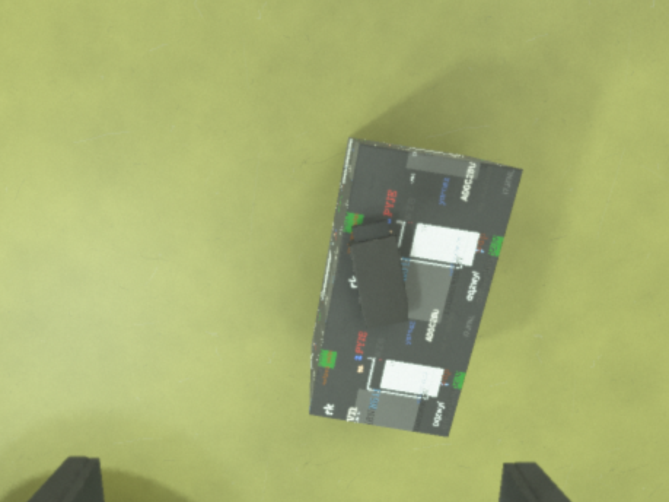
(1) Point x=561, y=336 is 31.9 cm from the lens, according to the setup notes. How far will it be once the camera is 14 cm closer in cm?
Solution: That comes to 17.9 cm.
